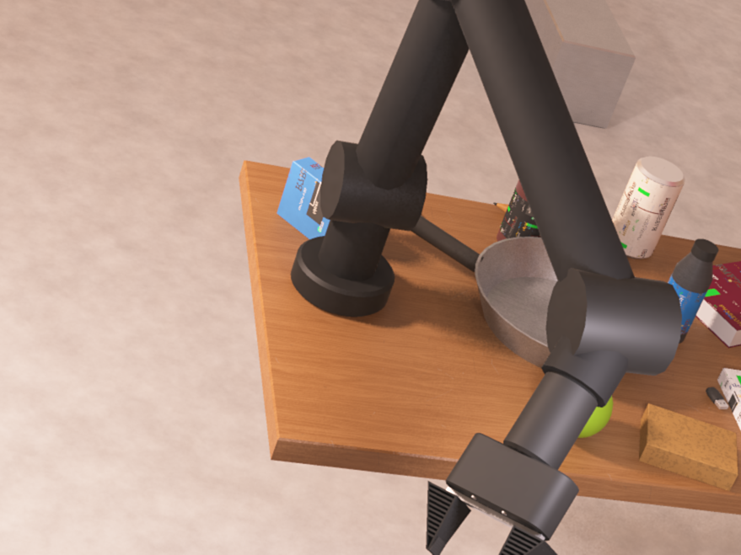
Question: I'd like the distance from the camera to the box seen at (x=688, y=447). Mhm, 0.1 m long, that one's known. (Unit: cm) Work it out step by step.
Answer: Physical size = 10.0 cm (given)
Edge pixels: (640, 430), (737, 463)
Size in pixels = √((737 - 640)² + (463 - 430)²) = 102 px
Focal length ≈ 1660 px
Depth = focal length × physical size / size in pixels = 1660 × 10.0 / 102 = 162.7 cm
